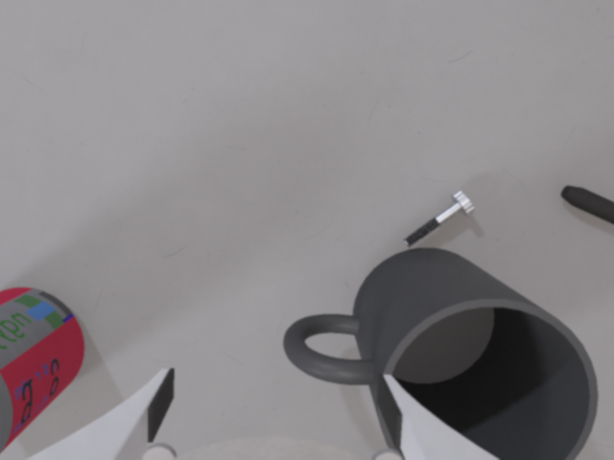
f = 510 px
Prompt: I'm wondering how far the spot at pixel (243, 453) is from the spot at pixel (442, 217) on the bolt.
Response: 0.219m.

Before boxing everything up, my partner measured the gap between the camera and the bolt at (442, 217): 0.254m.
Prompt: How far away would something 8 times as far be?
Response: 2.032m.

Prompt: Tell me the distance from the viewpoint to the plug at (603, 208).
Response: 0.254m.

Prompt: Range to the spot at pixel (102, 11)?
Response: 0.246m.

